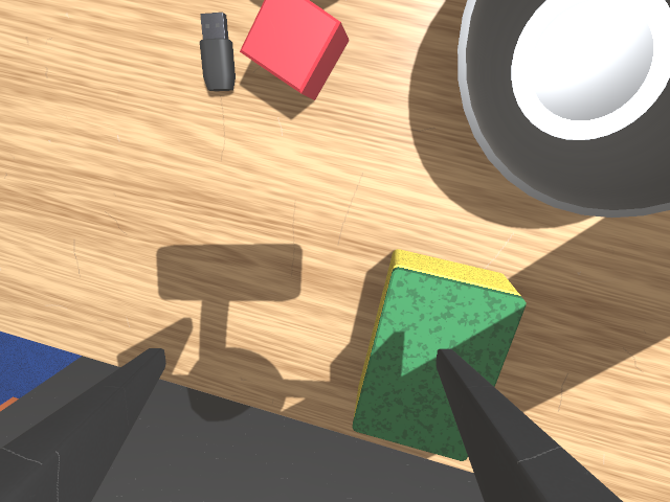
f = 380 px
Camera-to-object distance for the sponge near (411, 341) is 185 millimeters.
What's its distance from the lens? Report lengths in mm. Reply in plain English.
The stated value is 185 millimeters.

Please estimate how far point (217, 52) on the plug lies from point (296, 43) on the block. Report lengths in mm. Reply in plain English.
51 millimeters

